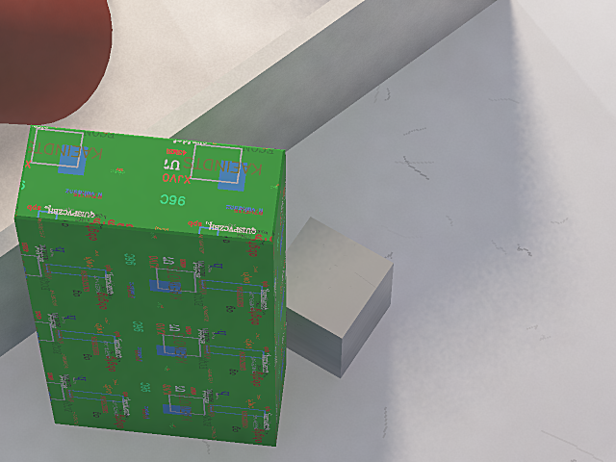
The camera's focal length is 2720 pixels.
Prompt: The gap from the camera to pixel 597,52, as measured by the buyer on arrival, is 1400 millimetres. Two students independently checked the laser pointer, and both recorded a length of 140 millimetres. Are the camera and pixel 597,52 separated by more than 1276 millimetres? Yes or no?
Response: yes

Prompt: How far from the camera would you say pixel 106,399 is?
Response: 1270 millimetres

